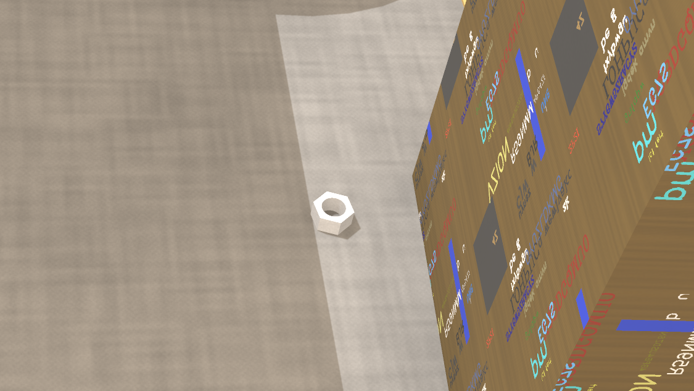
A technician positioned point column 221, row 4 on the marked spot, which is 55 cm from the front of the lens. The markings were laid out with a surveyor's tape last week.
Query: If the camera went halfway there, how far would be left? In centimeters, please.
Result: 27.5 cm
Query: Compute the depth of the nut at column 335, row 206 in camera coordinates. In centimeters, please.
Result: 48.6 cm
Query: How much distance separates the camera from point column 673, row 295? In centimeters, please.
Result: 32.4 cm
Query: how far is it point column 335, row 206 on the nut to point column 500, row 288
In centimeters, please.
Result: 10.5 cm
